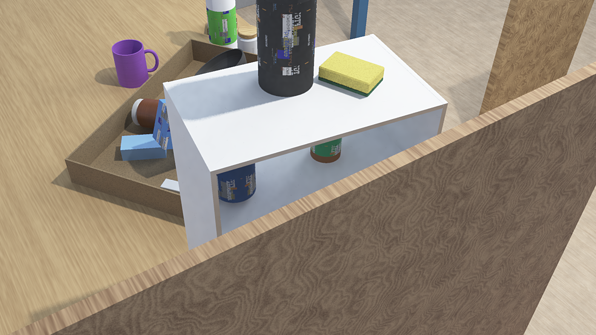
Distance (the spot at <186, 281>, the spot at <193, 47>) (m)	1.36
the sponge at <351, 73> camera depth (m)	0.94
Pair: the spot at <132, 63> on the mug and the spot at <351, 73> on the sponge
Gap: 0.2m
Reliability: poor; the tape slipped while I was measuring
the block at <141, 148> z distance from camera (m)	1.52
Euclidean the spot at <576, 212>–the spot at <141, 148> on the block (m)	1
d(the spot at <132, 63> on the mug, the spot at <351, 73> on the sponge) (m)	0.96
